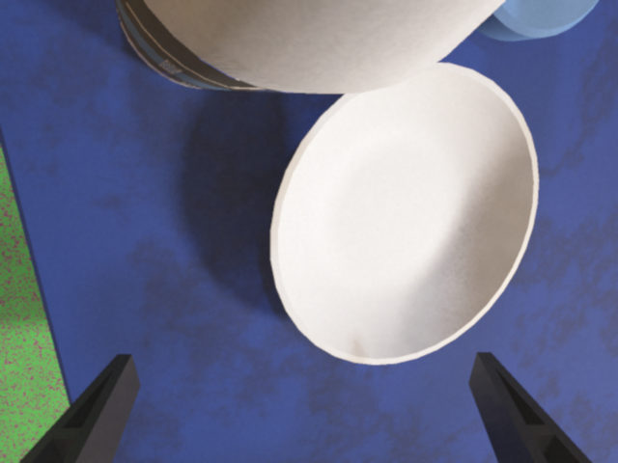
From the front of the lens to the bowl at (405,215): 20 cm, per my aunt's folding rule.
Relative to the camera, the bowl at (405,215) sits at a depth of 20 cm.
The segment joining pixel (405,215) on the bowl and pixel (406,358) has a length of 6.7 cm.
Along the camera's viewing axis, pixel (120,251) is 16.1 cm out.
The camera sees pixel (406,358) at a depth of 20 cm.
